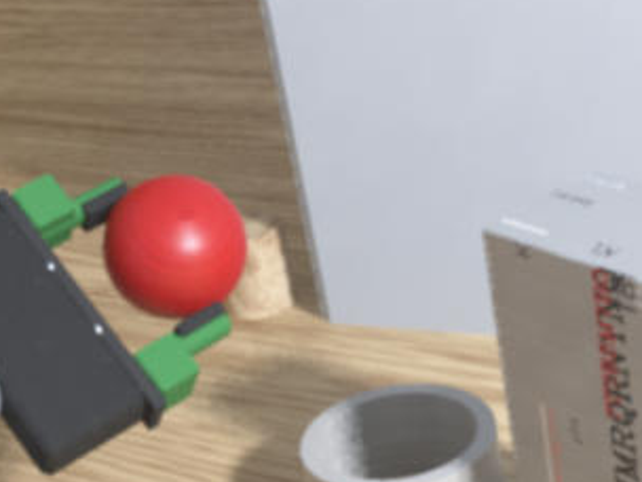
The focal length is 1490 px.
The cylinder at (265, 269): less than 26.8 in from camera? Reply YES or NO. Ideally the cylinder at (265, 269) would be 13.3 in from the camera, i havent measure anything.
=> NO
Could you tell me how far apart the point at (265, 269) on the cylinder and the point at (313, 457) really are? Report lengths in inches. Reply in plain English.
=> Between the point at (265, 269) on the cylinder and the point at (313, 457), the distance is 10 in.
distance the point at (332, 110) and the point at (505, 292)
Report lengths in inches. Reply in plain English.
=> The vector from the point at (332, 110) to the point at (505, 292) has a length of 10.8 in.
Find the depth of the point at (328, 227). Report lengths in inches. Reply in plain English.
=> Seen from the camera, the point at (328, 227) lies at a depth of 35.2 in.
